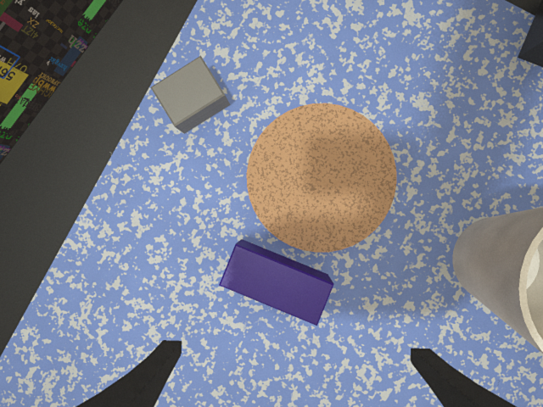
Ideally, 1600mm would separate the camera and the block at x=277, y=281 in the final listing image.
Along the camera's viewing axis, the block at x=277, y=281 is 201mm out.
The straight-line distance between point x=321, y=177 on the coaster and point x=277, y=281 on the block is 74mm.
